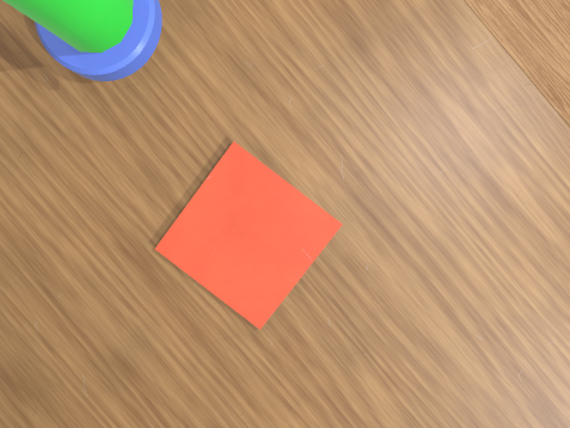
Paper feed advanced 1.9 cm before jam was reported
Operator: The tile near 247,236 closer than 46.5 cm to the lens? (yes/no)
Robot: yes
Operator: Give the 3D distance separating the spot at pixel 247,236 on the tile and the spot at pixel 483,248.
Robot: 17.6 cm
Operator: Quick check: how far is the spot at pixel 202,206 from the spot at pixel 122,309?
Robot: 10.6 cm
